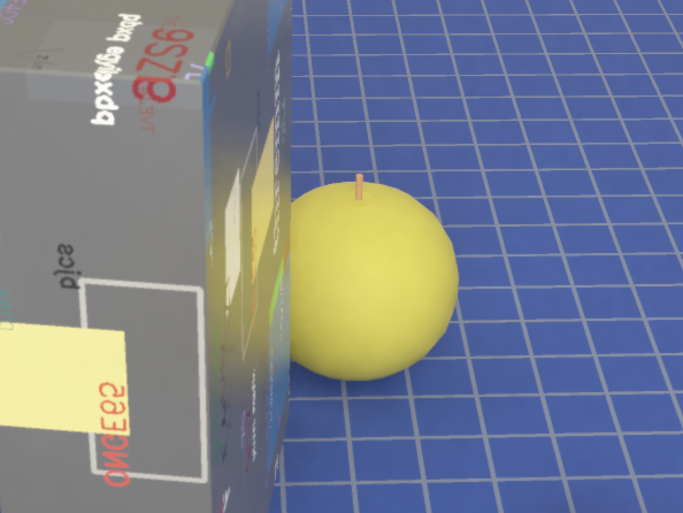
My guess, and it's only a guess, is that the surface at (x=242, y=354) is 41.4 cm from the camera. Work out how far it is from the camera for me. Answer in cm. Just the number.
51.1
